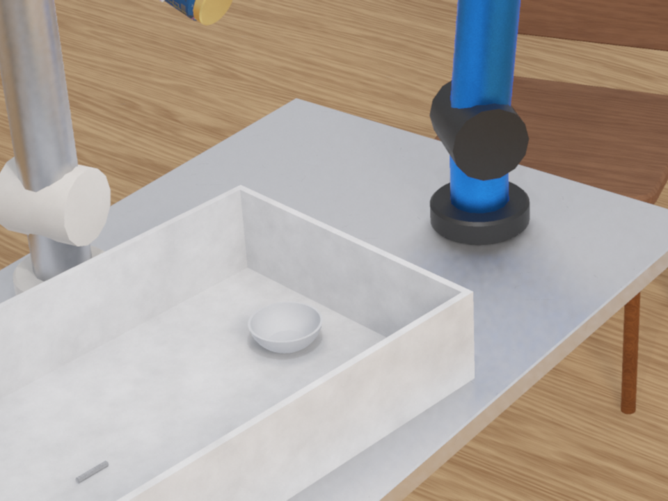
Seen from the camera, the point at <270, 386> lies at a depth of 2.04 m.
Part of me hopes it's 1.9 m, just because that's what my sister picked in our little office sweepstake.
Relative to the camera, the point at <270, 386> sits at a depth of 2.04 m.
